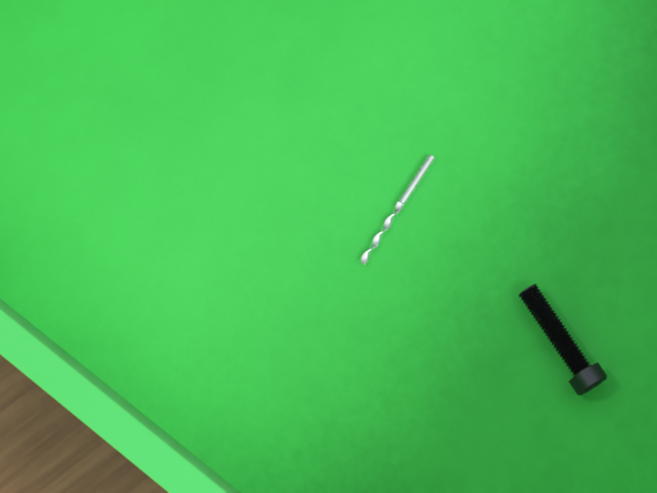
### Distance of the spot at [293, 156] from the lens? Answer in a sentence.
I'd say 0.453 meters.

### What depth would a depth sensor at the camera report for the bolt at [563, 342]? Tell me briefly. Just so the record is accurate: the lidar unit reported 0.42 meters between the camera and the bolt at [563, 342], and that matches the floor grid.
0.42 meters.

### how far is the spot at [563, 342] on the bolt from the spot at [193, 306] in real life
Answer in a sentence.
I get 0.135 meters.

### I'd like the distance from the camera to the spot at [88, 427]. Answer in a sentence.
It's 0.433 meters away.

